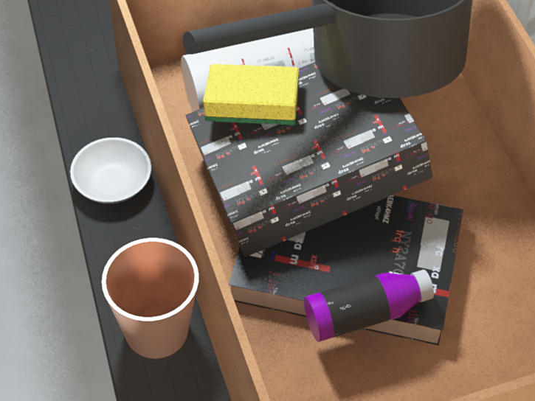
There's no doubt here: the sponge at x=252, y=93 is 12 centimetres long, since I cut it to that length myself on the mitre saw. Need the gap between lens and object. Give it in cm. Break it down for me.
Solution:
Physical size ≈ 12.0 cm, as given
Edges: (204, 92), (297, 96)
Size in the image = √((297 − 204)² + (96 − 92)²) = 93 px
Focal length ≈ 1180 px
Distance from the camera = focal length × physical size / size in the image = 1180 × 12.0 / 93 = 152.3 cm
